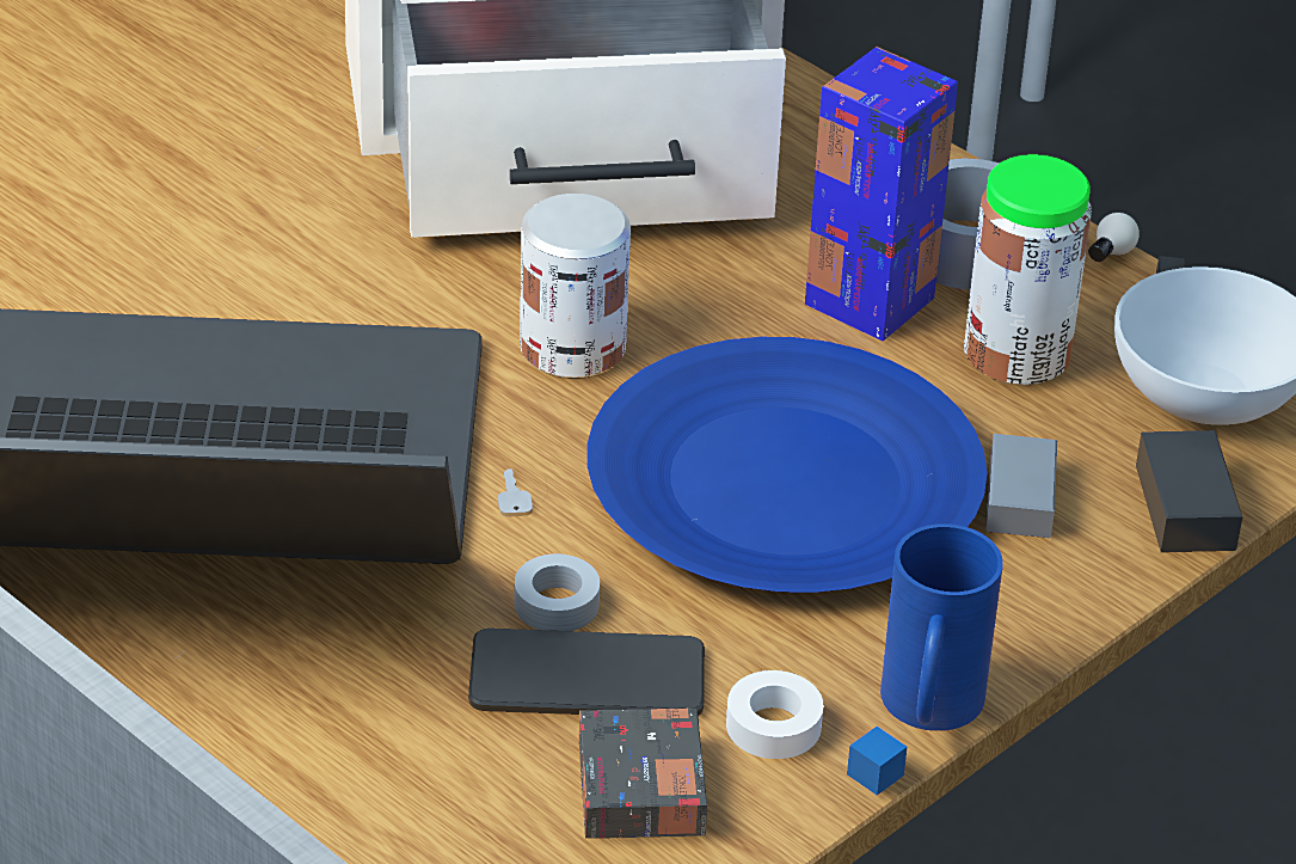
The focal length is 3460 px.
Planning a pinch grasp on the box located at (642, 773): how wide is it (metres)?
About 0.07 m

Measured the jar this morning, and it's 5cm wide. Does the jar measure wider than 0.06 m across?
No

